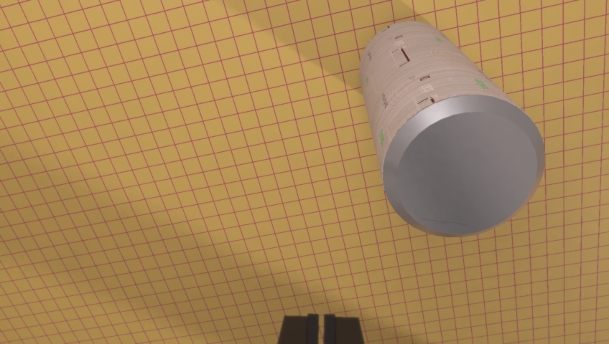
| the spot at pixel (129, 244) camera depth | 0.344 meters. |
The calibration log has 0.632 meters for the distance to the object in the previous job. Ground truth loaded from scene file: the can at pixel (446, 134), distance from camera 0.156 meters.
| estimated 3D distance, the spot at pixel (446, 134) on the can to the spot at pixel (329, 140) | 0.151 meters. |
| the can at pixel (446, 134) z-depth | 0.156 meters. |
